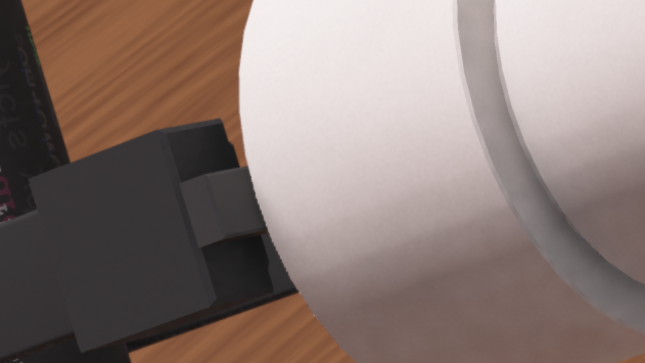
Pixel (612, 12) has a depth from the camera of 86.6 centimetres.
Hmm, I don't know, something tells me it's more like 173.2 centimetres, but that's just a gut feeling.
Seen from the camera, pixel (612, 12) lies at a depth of 86.6 centimetres.
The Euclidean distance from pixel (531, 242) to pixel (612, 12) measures 3.9 centimetres.
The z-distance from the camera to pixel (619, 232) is 88 centimetres.
